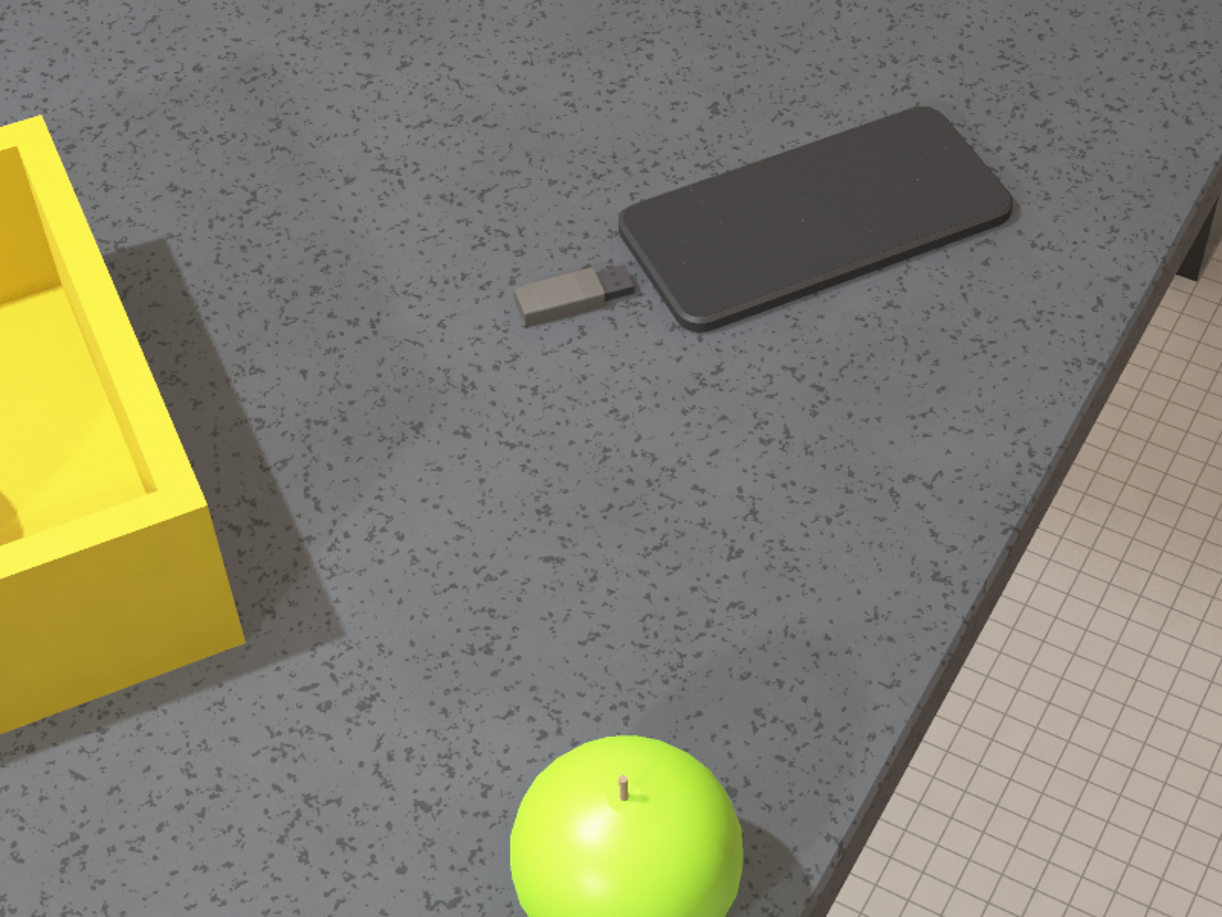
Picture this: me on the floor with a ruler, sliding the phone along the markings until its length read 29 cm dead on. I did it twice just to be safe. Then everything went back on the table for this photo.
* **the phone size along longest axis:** 29 cm
